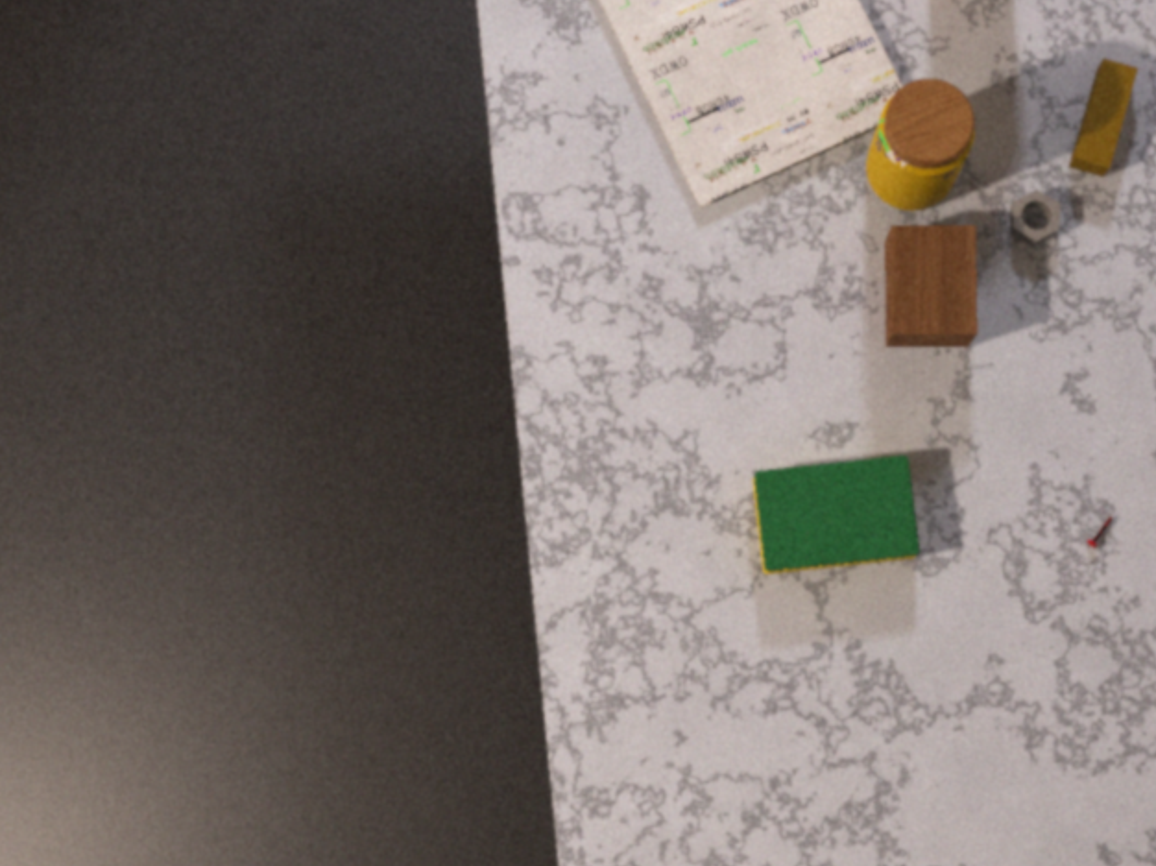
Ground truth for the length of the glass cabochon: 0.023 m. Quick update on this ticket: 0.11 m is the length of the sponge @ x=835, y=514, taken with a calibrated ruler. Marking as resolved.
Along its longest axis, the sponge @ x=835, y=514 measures 0.11 m.
